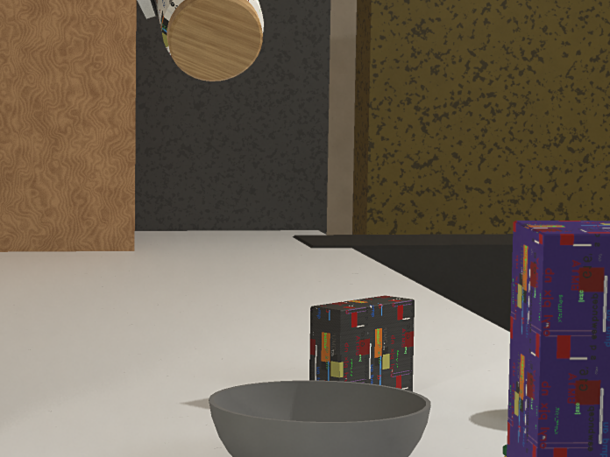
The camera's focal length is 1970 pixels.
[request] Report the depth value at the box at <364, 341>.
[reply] 147 cm
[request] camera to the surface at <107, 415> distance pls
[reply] 141.4 cm
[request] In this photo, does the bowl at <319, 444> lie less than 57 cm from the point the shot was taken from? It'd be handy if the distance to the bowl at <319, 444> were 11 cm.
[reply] No
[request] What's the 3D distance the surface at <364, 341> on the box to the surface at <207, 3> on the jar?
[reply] 27.7 cm
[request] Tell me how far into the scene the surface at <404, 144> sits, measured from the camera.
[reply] 371.4 cm
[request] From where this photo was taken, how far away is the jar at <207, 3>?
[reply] 140.5 cm
